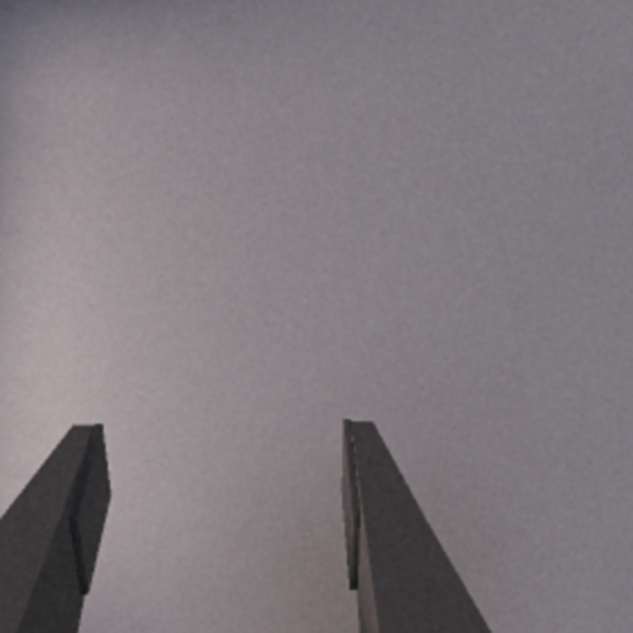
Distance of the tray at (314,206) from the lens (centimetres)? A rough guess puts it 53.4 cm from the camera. Approximately 24.4 cm.
